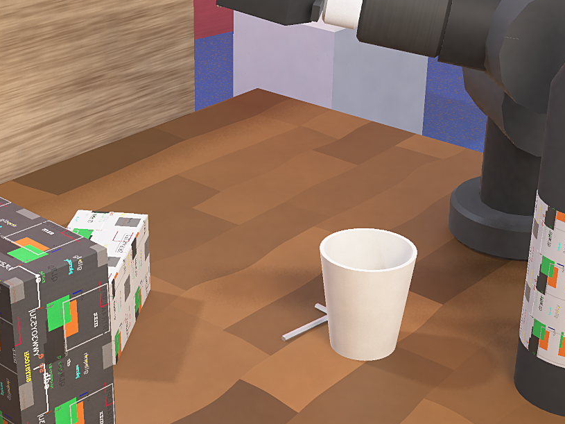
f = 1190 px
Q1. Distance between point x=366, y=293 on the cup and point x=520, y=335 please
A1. 4.6 inches

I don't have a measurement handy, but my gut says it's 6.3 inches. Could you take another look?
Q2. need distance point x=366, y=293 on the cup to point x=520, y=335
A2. 4.6 inches

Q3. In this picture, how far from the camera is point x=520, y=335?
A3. 34 inches

